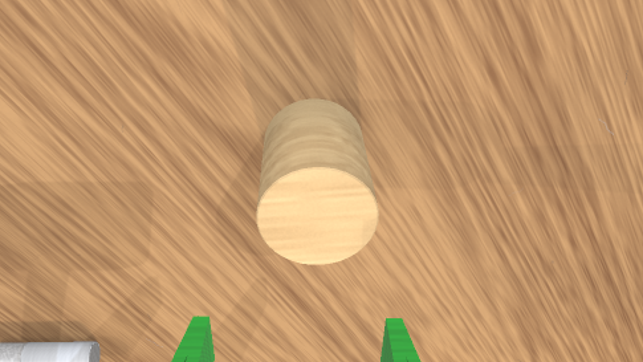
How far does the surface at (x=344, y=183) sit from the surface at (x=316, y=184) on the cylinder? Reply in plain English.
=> It's about 0.008 metres.
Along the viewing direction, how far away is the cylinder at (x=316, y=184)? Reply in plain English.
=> Looks like 0.148 metres.
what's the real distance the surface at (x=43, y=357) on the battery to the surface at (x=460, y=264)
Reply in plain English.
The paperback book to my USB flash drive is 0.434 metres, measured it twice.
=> Roughly 0.199 metres in a straight line.
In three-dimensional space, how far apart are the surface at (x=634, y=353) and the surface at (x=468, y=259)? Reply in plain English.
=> My estimate is 0.115 metres.
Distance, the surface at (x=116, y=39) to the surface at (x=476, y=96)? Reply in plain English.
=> I'd say 0.126 metres.
